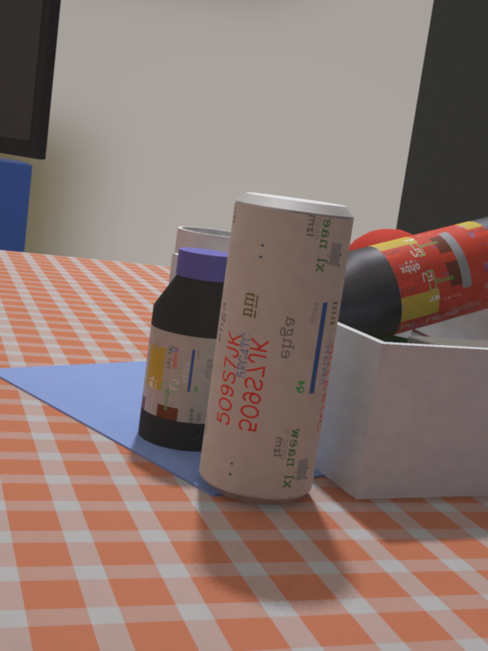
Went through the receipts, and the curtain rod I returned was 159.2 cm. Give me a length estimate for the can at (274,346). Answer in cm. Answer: 13.4 cm
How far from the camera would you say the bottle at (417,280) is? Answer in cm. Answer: 53.7 cm
